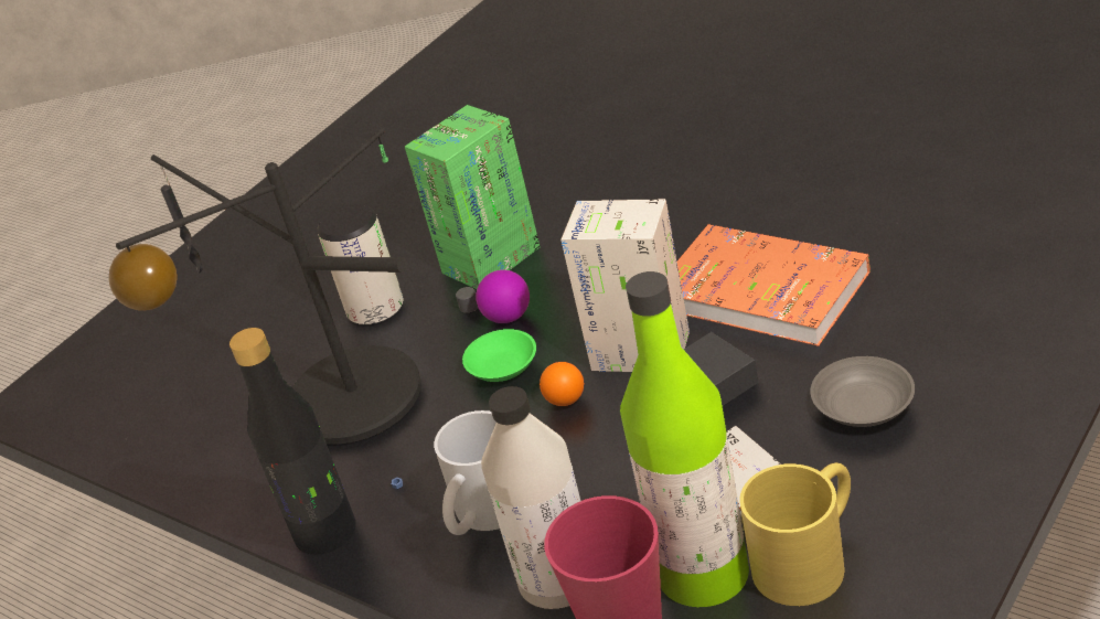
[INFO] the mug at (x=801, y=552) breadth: 72 mm
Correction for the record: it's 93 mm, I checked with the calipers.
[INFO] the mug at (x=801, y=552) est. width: 93 mm
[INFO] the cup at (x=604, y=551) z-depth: 1464 mm
